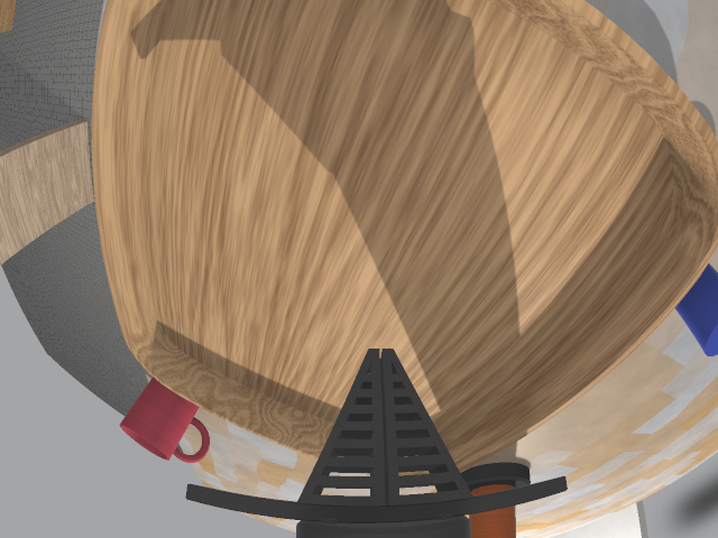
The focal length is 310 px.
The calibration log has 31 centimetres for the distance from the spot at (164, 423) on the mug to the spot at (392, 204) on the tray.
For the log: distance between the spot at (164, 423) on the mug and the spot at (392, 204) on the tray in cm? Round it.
31
